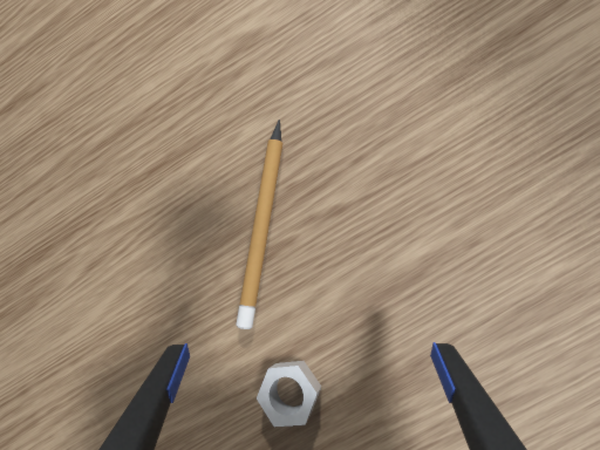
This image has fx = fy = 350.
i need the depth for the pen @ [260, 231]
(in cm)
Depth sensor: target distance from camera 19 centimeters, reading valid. 19 centimeters
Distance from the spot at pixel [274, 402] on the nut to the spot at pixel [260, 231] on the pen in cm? 8.5 centimeters
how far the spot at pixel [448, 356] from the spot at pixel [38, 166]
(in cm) 27.5 centimeters
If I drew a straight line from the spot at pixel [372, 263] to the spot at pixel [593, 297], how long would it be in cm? 9.8 centimeters
